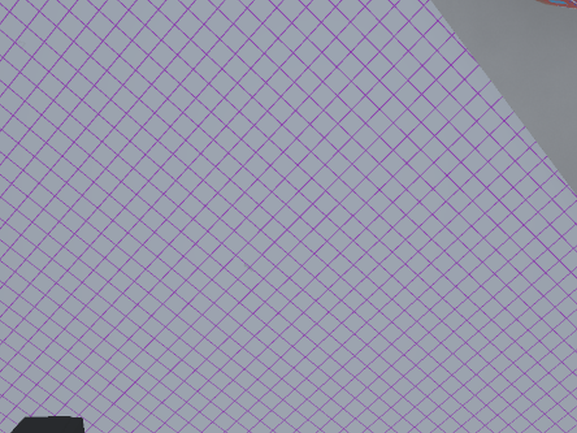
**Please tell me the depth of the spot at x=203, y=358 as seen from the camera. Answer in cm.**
Around 34 cm.

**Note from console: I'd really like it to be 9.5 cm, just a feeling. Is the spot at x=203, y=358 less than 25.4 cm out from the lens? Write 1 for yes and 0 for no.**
0

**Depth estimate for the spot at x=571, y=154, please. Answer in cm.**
29.6 cm, roughly.

